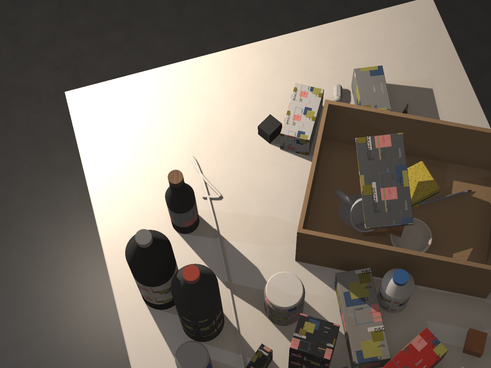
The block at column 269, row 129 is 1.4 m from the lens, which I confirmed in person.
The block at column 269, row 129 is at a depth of 1.4 m.
